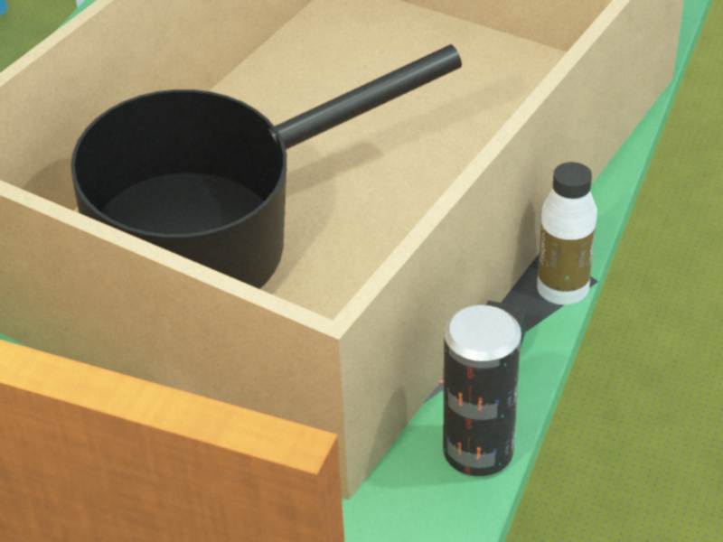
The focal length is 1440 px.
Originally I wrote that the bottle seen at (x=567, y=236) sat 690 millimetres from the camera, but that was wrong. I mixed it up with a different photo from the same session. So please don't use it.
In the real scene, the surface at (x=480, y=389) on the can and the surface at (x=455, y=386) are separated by 20 millimetres, point to point.
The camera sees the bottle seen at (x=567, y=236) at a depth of 1139 millimetres.
